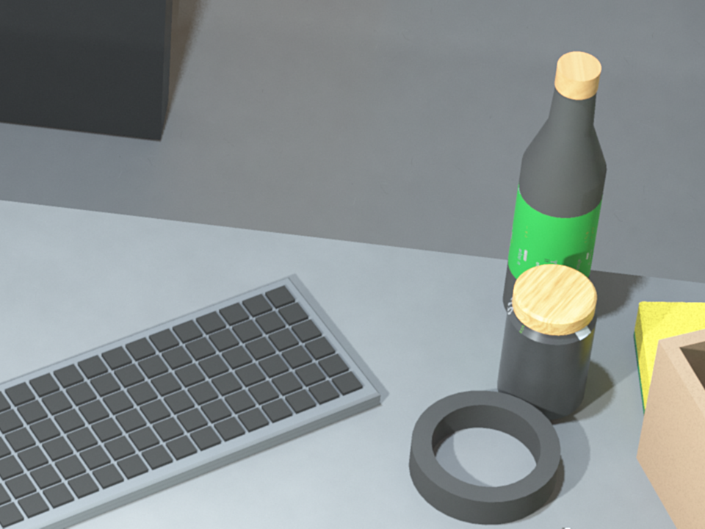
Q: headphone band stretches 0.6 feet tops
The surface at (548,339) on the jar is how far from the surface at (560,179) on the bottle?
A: 0.4 feet
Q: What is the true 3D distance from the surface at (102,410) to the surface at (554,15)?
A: 4.6 feet
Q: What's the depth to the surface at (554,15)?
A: 12.3 feet
